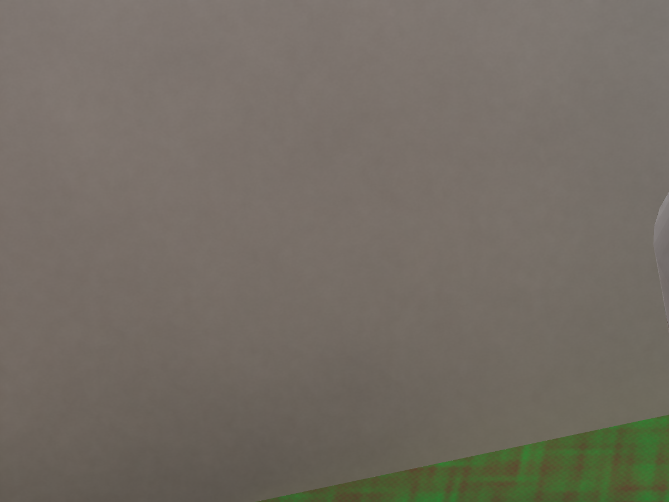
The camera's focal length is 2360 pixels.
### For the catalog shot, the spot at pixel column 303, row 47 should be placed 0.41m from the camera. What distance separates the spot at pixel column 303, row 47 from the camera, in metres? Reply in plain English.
That's 0.543m.

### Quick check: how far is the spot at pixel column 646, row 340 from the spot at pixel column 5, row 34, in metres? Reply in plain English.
I'd say 0.185m.

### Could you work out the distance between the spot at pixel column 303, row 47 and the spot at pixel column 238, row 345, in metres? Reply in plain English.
The distance is about 0.091m.

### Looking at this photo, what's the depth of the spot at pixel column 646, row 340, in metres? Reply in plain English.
About 0.607m.

